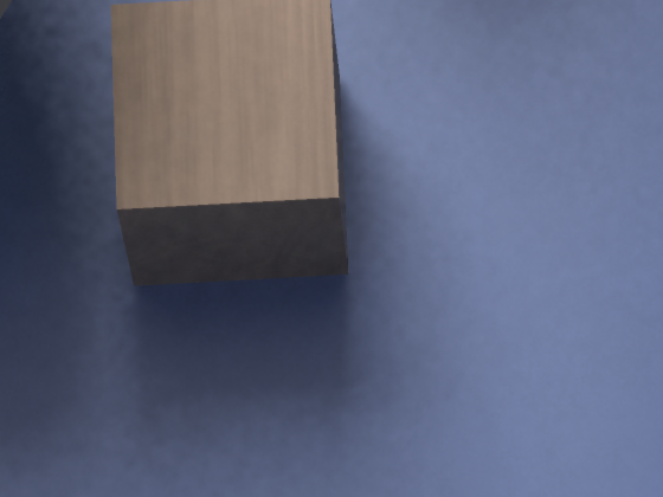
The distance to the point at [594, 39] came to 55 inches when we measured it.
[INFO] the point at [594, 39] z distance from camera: 55 inches
